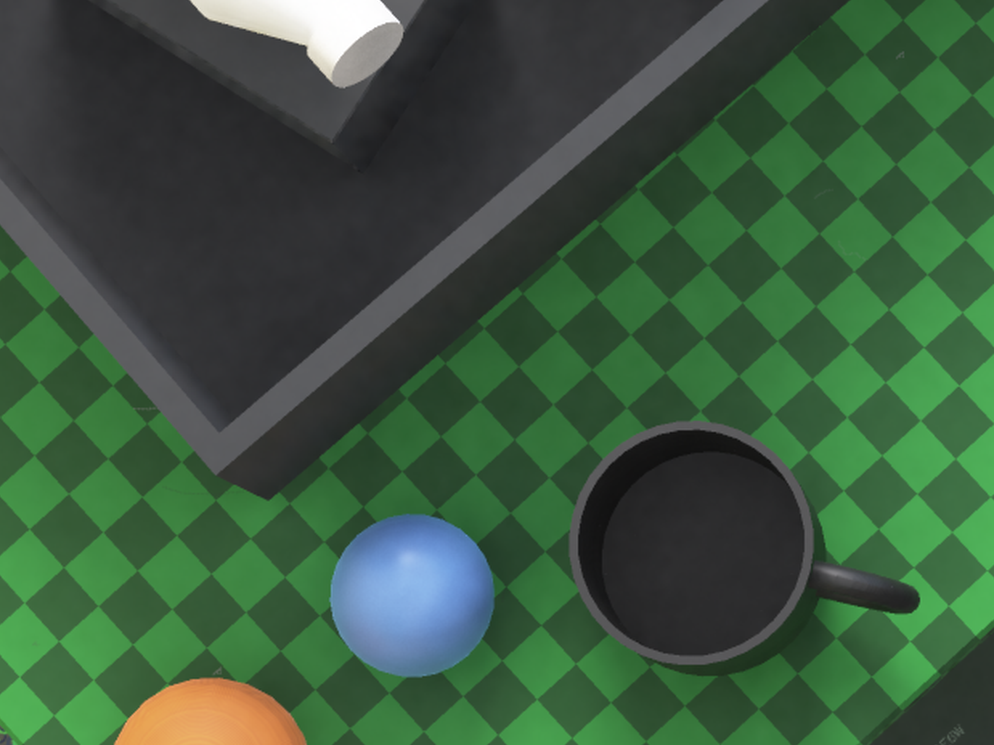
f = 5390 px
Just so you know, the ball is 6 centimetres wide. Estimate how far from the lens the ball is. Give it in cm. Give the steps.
Actual size = 6.0 cm (from the question)
Edge pixels: (331, 595), (493, 595)
Apparent size = 493 - 331 = 162 px
Distance = focal length * actual size / apparent size = 5390 * 6.0 / 162 = 199.6 cm
